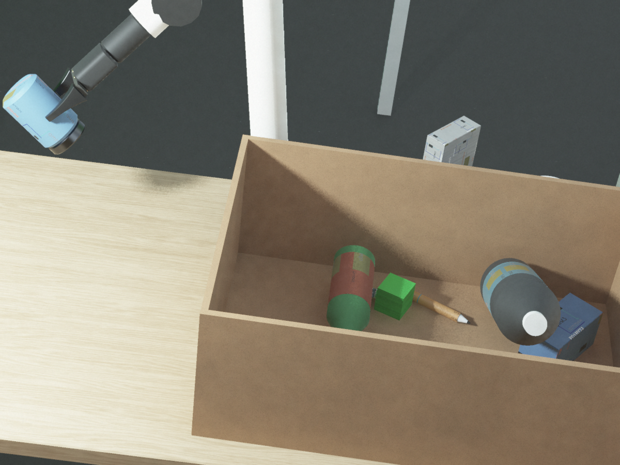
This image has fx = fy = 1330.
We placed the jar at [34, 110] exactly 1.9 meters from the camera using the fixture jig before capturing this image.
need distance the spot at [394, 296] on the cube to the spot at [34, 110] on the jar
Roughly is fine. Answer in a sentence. It comes to 0.6 meters.
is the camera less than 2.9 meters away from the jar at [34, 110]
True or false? True.
